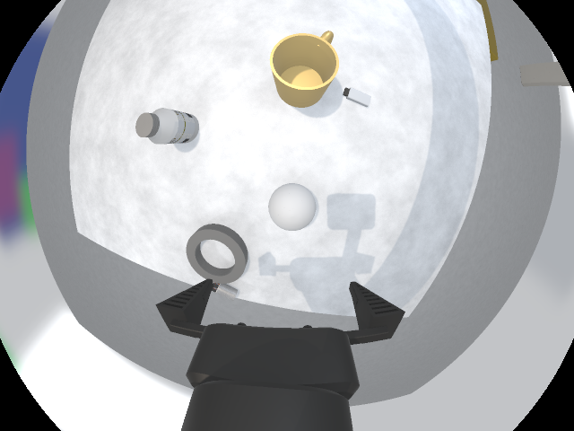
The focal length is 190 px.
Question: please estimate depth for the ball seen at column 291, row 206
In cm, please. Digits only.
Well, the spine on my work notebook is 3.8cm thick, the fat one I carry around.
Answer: 23.8

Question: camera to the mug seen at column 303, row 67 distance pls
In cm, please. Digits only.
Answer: 22.7

